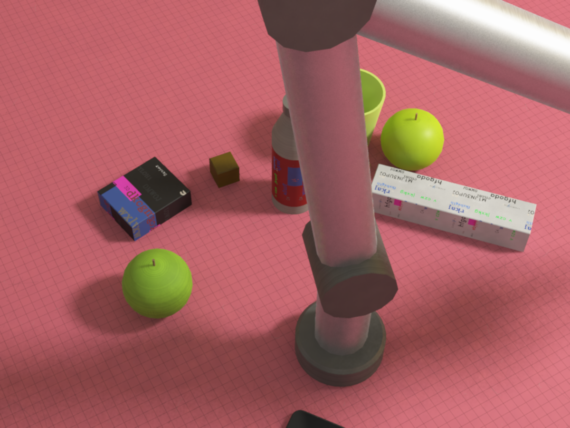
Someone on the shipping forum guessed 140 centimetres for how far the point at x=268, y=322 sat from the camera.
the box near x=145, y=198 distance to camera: 111.7 centimetres
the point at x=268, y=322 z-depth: 104.9 centimetres
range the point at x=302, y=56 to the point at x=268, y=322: 46.6 centimetres
